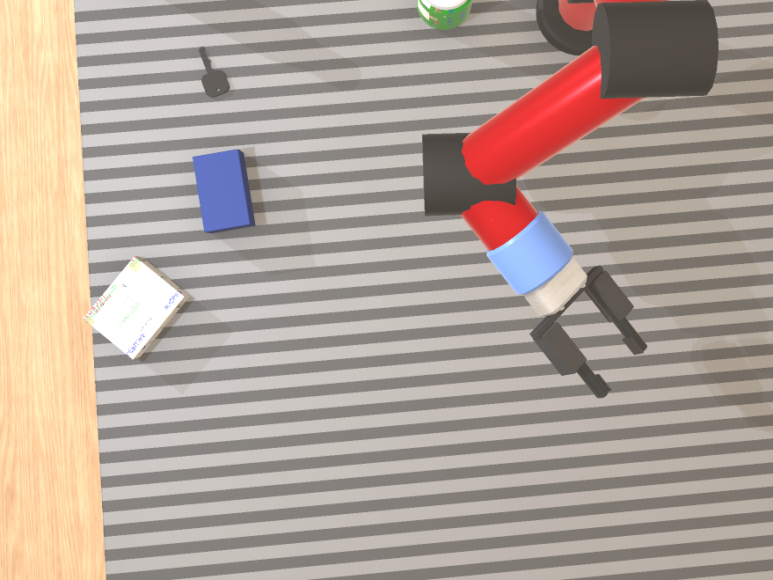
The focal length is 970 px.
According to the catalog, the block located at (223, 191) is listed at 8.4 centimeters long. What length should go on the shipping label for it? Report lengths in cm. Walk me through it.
True size = 8.4 cm (your figure)
So the length is 8.4 cm.
